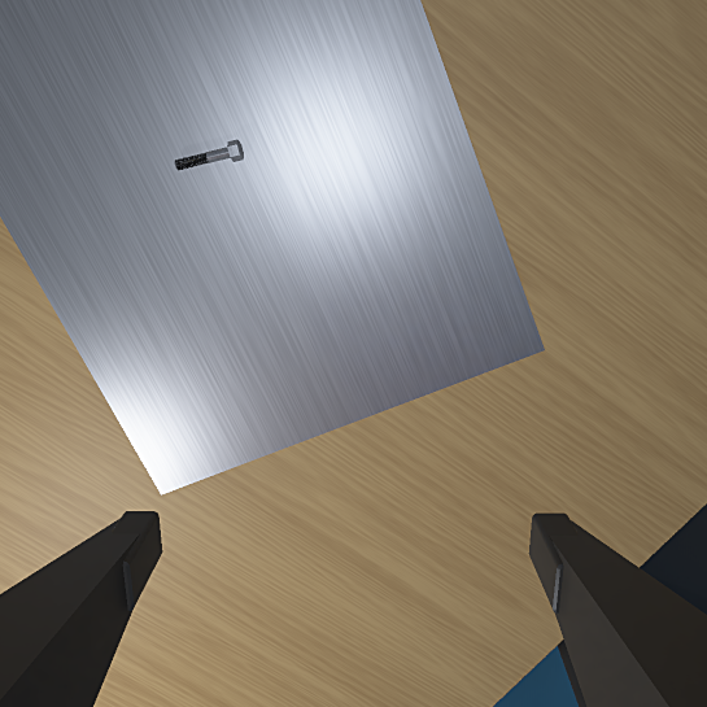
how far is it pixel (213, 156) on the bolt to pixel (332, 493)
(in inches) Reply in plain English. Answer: Going straight from pixel (213, 156) on the bolt to pixel (332, 493) covers 8.4 inches.
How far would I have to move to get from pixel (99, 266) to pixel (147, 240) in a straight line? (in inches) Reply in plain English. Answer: Pixel (99, 266) and pixel (147, 240) are 1.3 inches apart.
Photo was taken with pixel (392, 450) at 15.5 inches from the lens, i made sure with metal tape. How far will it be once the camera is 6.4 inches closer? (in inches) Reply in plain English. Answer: That comes to 9.1 inches.
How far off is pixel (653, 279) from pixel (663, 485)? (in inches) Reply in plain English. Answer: The vector from pixel (663, 485) to pixel (653, 279) has a length of 5.2 inches.
